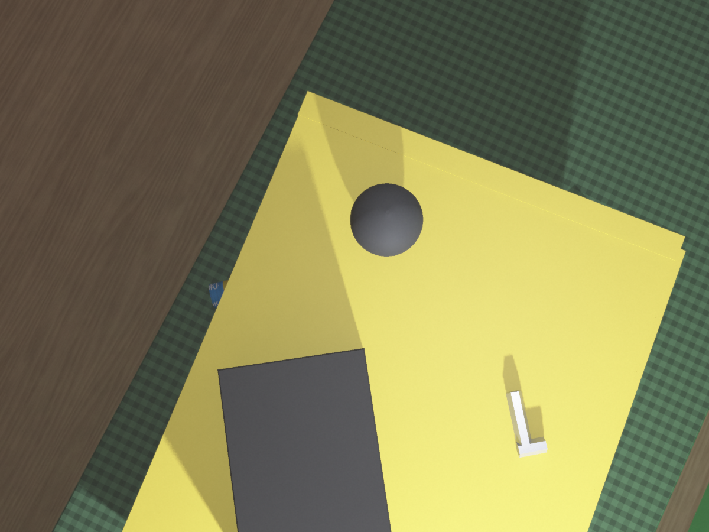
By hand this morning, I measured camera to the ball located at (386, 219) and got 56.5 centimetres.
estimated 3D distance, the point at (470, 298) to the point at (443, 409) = 8 centimetres
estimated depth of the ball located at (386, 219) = 56.5 centimetres
